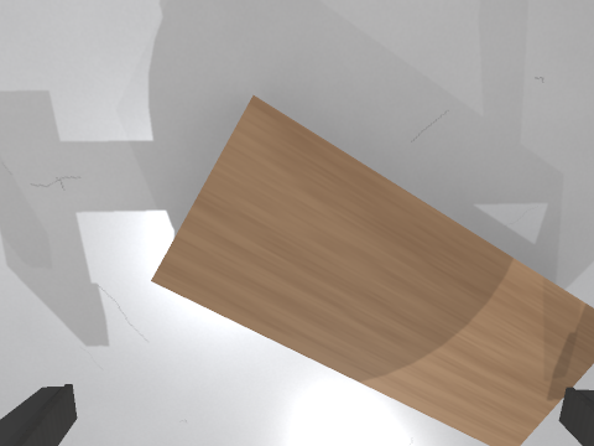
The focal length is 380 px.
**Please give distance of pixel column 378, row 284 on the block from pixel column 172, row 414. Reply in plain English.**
They're about 7.4 cm apart.

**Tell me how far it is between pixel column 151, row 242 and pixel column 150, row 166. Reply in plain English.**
1.9 cm or so.

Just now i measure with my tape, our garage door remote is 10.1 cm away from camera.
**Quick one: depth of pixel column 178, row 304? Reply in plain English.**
Depth: 10.1 cm.

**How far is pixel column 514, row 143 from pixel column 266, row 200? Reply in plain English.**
Looks like 6.7 cm.

